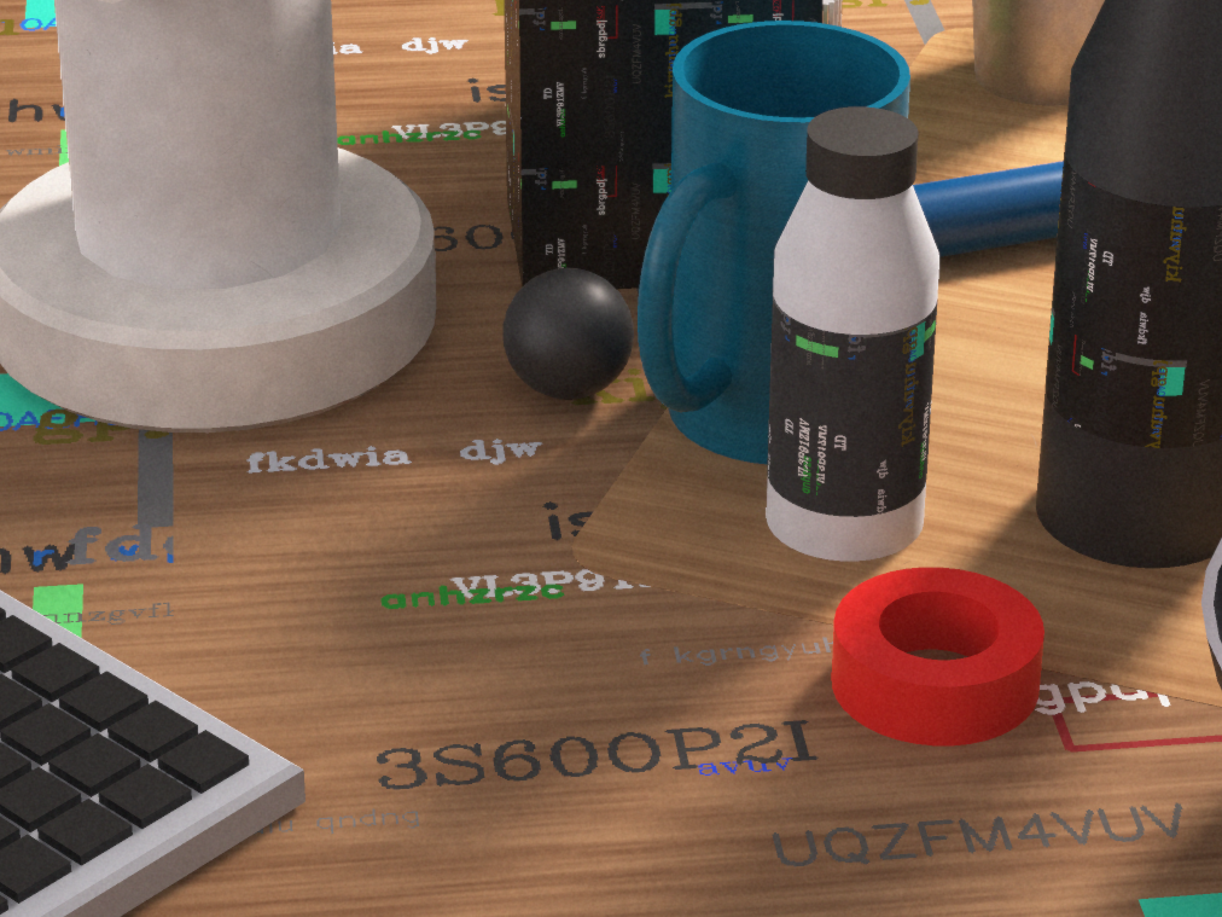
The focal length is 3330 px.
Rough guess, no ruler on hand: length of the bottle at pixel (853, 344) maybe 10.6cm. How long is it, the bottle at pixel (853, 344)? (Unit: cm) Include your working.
Distance from the camera ≈ 92.5 cm
Opposite edges: (845, 559), (862, 106)
Size in the image = sqrt((862 - 845)^2 + (559 - 106)^2) = 453 px
Actual size = distance from the camera * size in the image / focal length = 92.5 * 453 / 3330 = 12.6 cm
